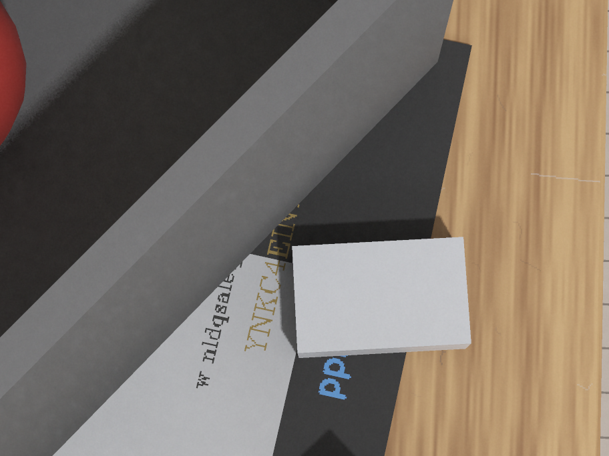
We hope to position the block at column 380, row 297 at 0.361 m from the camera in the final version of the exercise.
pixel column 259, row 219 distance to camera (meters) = 0.417
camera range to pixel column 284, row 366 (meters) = 0.444
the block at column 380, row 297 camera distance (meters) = 0.429
